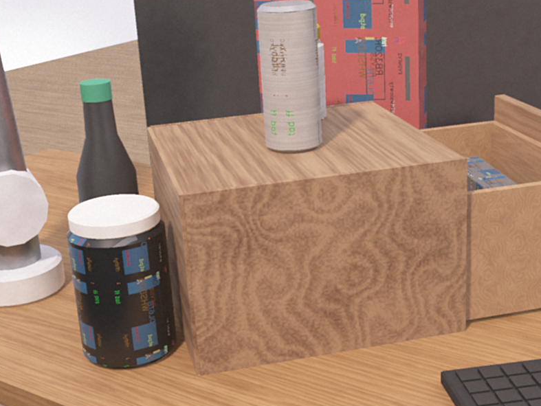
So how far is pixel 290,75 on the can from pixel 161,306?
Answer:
Approx. 9.3 inches.
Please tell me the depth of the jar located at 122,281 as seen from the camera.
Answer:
Approx. 31.3 inches.
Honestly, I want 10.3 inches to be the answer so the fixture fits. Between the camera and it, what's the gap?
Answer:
Approx. 31.3 inches.
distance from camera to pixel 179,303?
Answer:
Approx. 34.6 inches.
